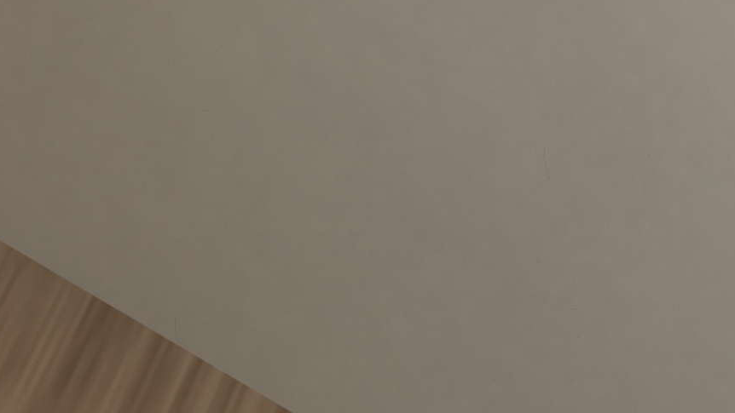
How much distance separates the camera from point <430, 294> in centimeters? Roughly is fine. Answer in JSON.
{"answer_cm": 83}
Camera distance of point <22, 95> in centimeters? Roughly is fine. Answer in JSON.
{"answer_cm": 90}
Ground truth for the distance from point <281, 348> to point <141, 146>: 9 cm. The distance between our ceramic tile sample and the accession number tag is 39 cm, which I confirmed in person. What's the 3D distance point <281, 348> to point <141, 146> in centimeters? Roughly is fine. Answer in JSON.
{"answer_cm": 9}
